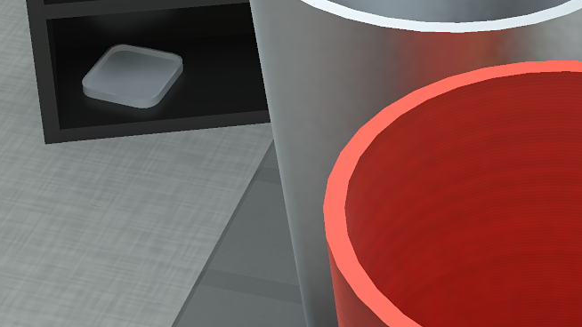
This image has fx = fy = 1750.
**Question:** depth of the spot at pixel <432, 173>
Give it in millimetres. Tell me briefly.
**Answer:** It's about 274 millimeters away.

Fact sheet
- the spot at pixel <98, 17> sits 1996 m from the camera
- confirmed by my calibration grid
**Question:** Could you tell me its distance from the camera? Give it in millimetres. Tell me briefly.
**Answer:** That 1996 m doesn't fit this picture. I'd estimate 1996 millimeters.

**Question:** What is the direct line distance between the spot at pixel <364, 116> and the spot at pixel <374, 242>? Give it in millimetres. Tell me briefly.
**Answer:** Around 56 millimeters, point to point.

